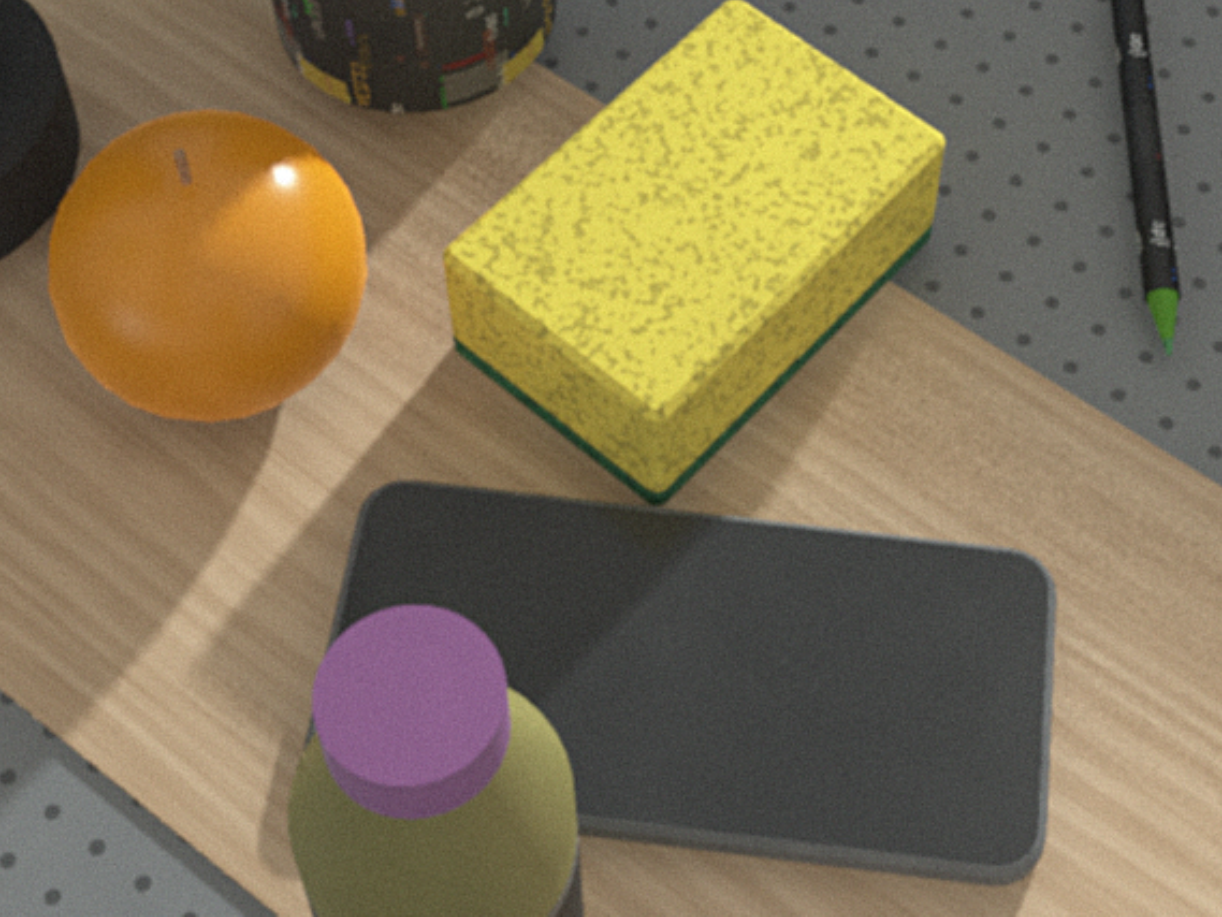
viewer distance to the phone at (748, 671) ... 21 in
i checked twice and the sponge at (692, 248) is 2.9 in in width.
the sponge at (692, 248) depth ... 21.7 in
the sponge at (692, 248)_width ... 2.9 in
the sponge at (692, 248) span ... 4.2 in
